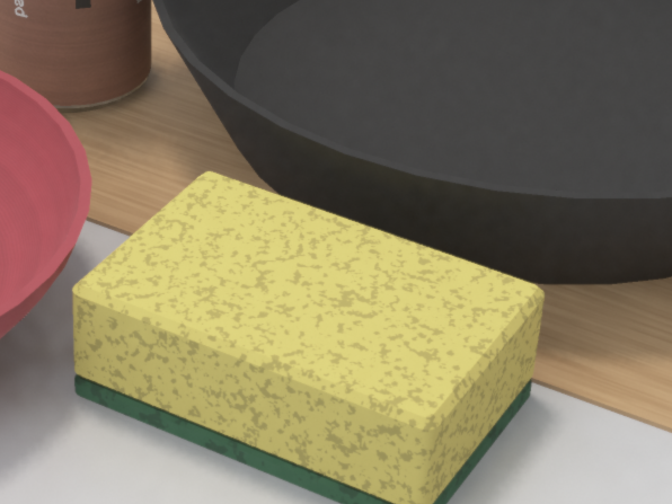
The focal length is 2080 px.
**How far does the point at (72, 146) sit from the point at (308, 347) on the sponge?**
About 0.103 metres.

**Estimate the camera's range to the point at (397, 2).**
About 0.708 metres.

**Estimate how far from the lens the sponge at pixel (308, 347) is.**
About 0.5 metres.

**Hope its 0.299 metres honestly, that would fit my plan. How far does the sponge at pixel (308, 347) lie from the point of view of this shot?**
About 0.5 metres.

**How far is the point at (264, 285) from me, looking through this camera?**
About 0.52 metres.

